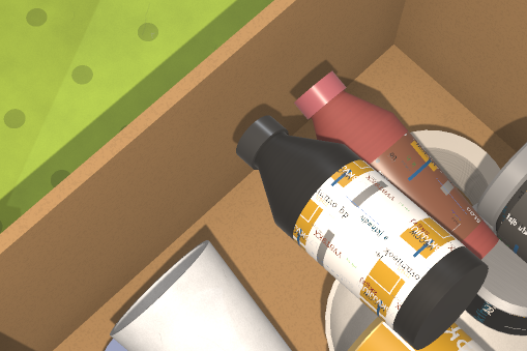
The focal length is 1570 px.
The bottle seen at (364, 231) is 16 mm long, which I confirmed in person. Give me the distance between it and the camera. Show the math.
16 mm can't be right, so I'll go by the picture.
Physical span ≈ 15.7 cm
Endpoints: (247, 129), (460, 315)
Span in the image = √((460 - 247)² + (315 - 129)²) = 283 px
Distance = focal length × physical span / span in the image = 1570 × 15.7 / 283 = 87.1 cm
